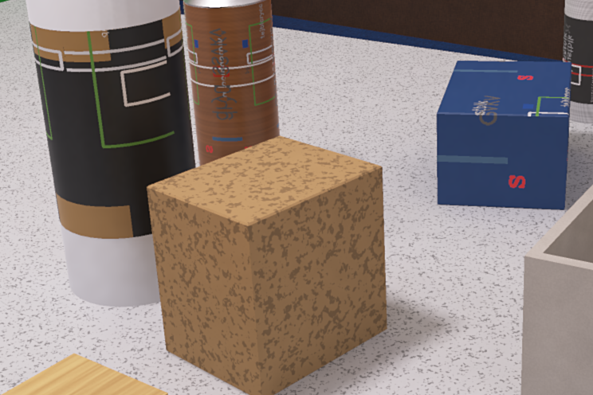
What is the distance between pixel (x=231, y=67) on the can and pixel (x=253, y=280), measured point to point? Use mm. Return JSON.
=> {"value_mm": 223}
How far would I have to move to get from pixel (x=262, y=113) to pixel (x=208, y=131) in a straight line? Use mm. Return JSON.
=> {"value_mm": 36}
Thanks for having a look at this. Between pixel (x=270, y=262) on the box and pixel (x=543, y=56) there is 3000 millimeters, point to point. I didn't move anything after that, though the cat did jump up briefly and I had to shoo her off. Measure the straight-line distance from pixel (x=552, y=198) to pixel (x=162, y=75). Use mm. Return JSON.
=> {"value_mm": 256}
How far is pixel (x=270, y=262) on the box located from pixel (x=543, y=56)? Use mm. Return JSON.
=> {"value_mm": 3000}
